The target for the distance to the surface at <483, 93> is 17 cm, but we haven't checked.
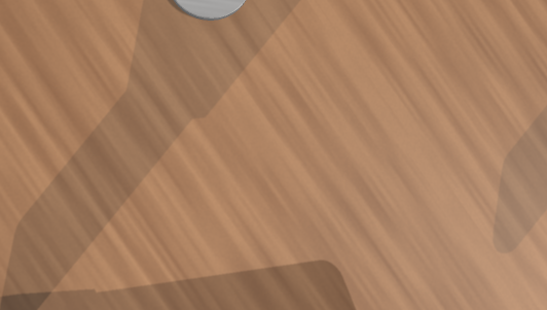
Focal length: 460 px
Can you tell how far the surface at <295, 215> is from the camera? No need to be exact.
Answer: 11 cm
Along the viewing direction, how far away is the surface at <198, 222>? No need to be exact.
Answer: 11 cm
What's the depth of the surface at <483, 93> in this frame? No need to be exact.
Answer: 13 cm
